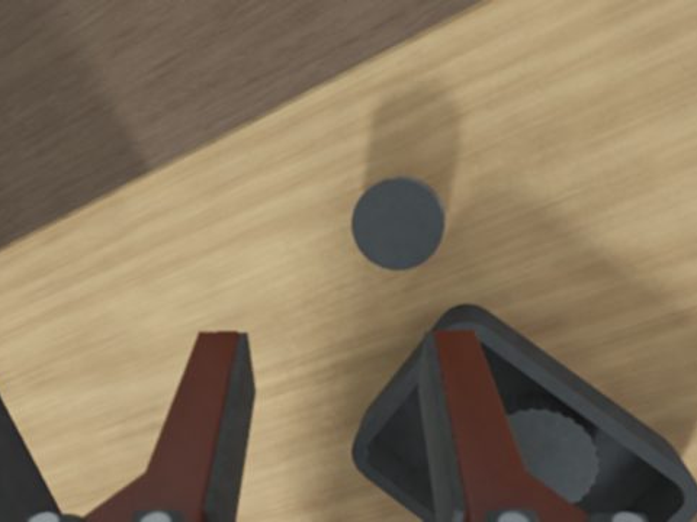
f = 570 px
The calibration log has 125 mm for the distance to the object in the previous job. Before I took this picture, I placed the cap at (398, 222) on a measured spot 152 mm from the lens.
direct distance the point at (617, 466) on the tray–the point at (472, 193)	88 mm
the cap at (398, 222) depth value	152 mm
